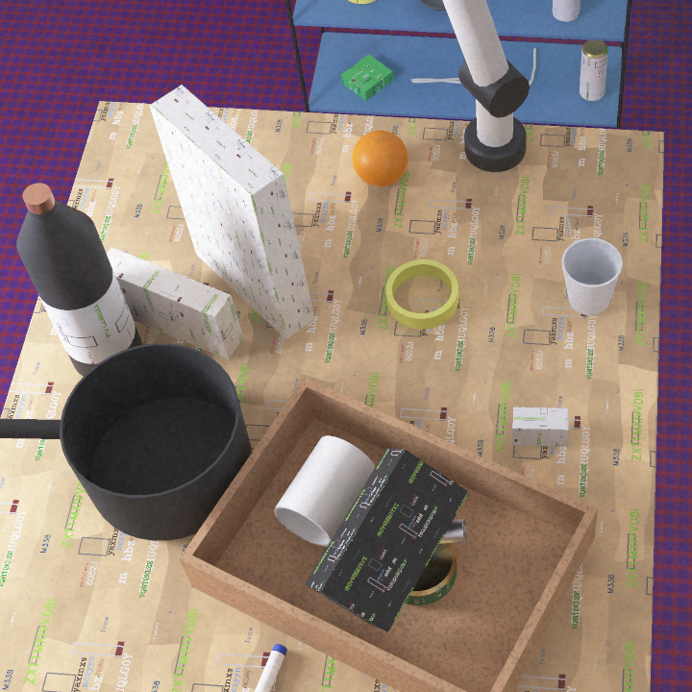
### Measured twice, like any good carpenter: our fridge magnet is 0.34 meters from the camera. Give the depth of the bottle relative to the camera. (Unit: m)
1.59 meters

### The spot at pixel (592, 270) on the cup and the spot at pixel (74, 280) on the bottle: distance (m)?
0.63 meters

